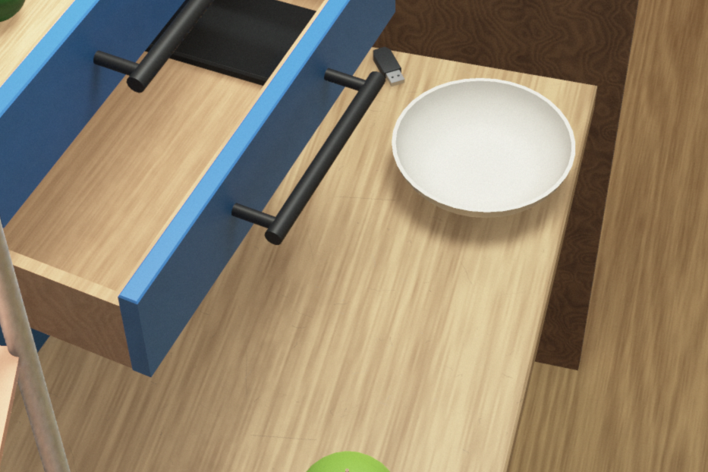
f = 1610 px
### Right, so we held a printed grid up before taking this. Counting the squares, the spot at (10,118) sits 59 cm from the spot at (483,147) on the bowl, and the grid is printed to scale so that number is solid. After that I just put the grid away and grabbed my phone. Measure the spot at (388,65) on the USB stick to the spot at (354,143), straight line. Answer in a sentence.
The distance from the spot at (388,65) on the USB stick to the spot at (354,143) is 9.4 cm.

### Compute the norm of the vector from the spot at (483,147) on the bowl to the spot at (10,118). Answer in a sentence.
A string stretched from the spot at (483,147) on the bowl to the spot at (10,118) would measure 59 cm.

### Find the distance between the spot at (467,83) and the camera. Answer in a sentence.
The camera is separated from the spot at (467,83) by 141.5 cm.

